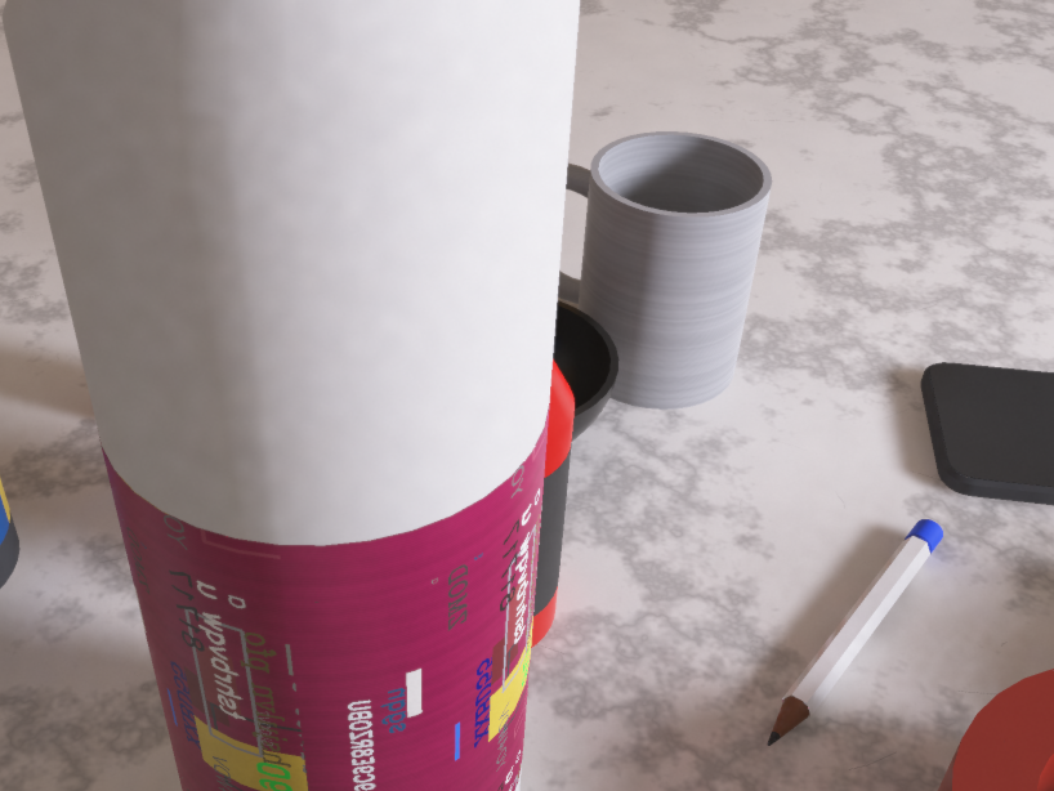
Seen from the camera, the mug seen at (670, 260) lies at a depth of 0.44 metres.
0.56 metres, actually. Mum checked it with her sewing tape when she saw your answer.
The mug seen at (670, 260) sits 0.56 metres from the camera.
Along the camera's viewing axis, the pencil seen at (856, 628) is 0.49 metres out.
